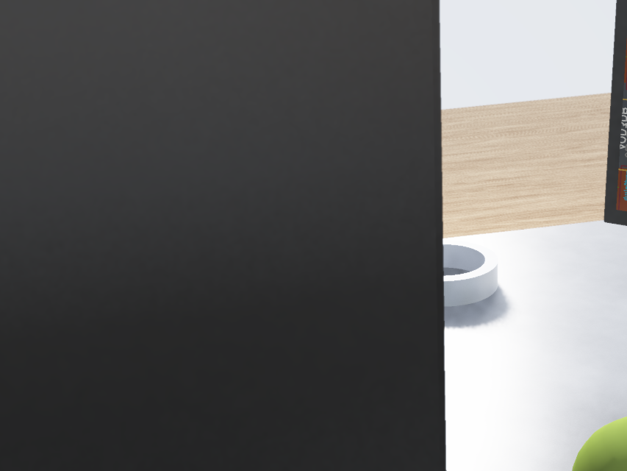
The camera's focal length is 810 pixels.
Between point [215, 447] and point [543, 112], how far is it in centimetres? About 505.2 centimeters
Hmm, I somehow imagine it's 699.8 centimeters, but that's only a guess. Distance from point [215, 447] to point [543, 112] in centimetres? About 505.2 centimeters
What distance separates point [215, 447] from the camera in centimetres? About 24.7 centimeters
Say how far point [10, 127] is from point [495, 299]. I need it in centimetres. About 56.2 centimeters
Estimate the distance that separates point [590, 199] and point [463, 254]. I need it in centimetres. About 285.7 centimeters
